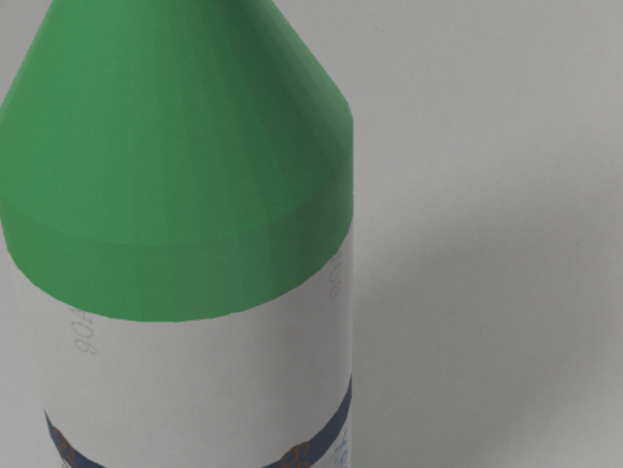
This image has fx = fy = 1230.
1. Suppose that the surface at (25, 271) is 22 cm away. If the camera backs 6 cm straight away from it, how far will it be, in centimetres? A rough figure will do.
28 cm
